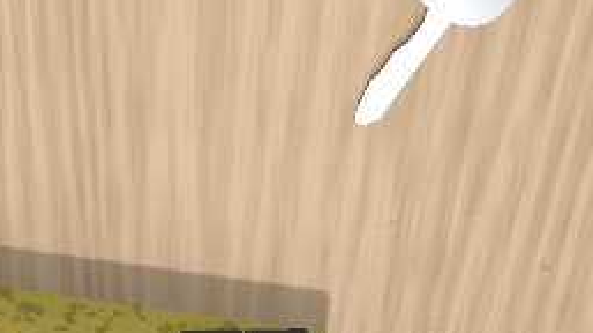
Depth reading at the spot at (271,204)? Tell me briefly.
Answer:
I'd estimate 22.6 centimetres.
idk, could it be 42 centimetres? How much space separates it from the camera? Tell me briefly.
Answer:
22.6 centimetres.
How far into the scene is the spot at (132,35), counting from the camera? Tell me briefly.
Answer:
It's about 20.5 centimetres away.
